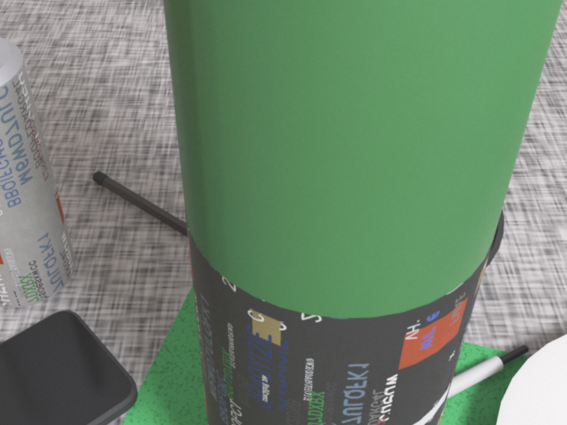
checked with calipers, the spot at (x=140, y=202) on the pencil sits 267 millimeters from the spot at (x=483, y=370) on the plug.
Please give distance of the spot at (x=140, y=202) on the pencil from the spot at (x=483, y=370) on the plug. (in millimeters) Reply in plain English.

267 millimeters

